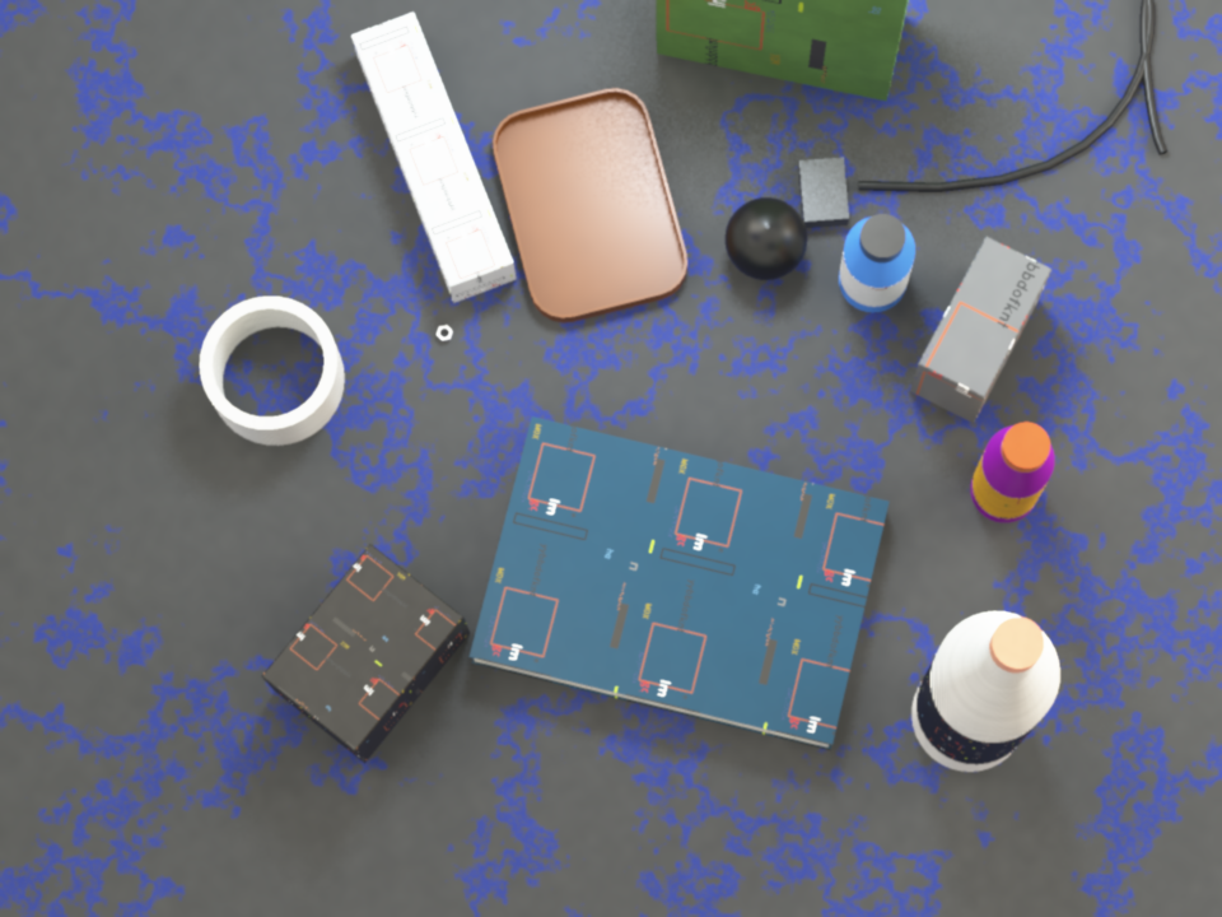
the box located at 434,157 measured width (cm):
5
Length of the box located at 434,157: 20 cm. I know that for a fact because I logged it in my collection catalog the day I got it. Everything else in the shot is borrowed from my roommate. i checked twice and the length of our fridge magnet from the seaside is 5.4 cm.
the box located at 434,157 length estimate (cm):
20
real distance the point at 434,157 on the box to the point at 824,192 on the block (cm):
27
